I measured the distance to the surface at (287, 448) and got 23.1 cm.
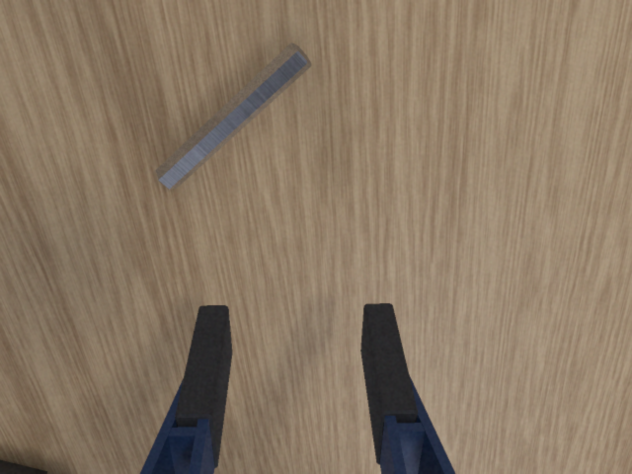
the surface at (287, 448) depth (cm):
23.1
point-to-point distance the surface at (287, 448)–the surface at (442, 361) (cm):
7.3
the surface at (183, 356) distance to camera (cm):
20.3
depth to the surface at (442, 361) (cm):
20.9
